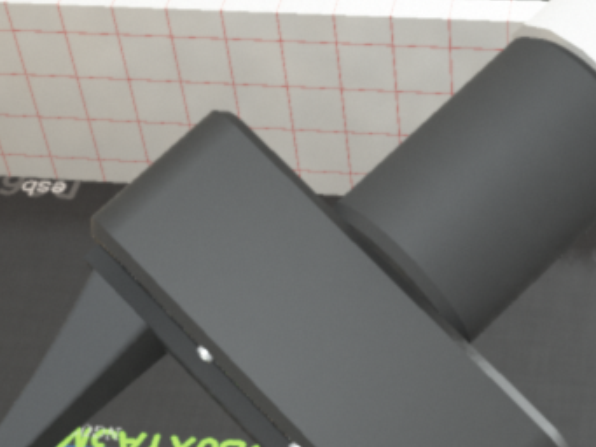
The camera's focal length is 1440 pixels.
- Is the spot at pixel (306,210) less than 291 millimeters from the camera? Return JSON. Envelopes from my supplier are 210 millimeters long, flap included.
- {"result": false}
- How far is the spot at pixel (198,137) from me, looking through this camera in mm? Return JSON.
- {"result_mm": 377}
